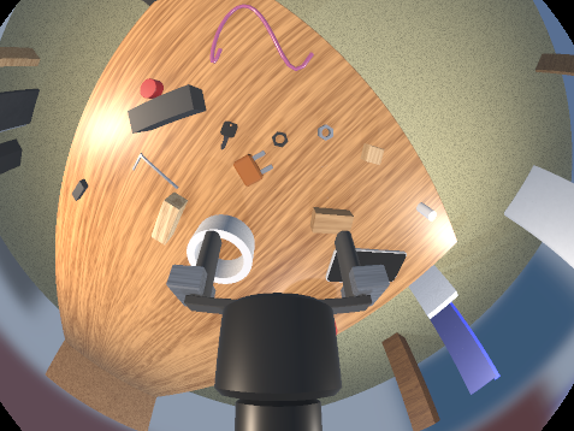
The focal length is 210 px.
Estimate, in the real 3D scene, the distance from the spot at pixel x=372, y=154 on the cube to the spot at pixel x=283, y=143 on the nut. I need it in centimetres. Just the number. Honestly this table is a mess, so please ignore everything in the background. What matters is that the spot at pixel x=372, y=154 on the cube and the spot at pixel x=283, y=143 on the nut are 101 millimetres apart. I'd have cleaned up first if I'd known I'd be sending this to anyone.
10.1
